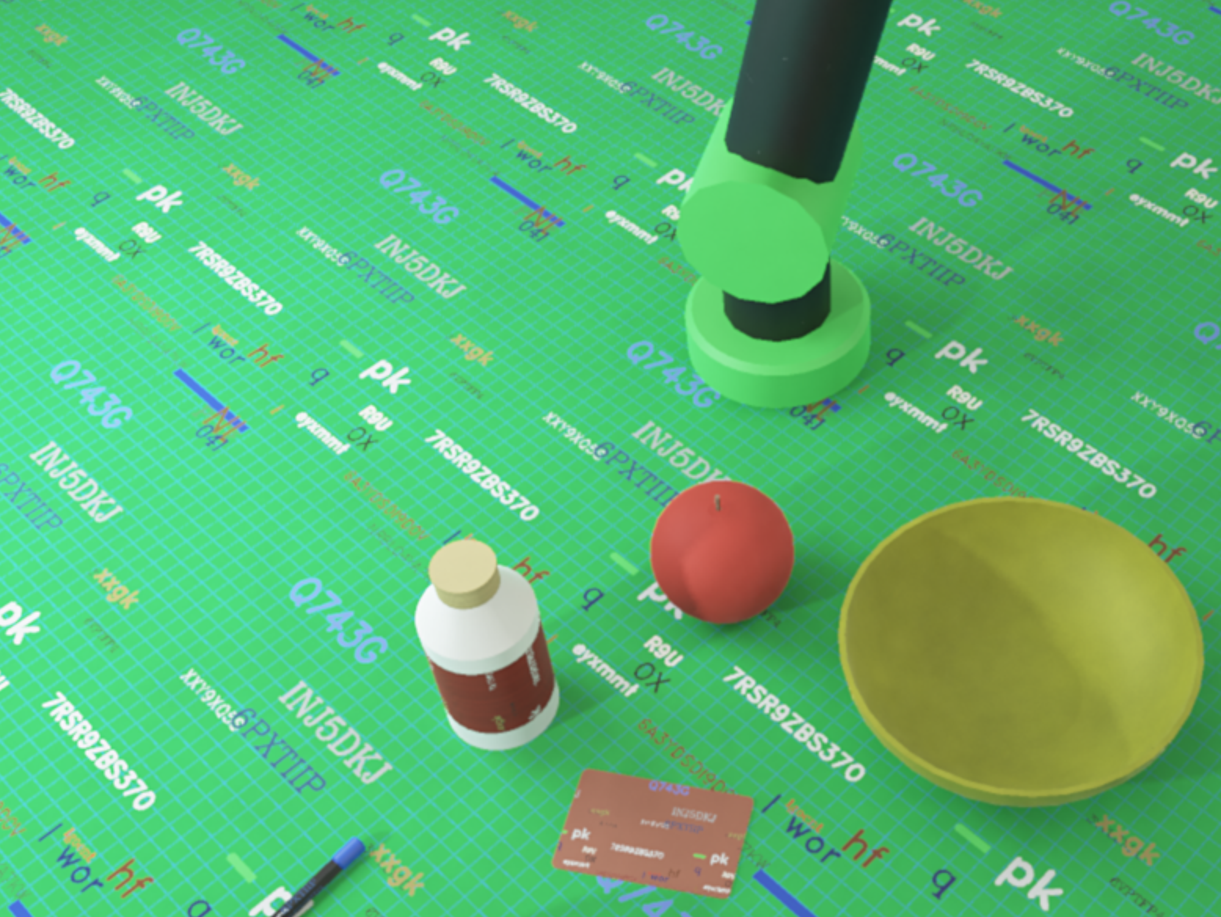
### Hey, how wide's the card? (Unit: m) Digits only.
0.05

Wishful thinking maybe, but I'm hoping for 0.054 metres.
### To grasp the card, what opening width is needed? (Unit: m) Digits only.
0.05

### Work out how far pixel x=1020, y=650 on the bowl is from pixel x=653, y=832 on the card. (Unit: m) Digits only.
0.208

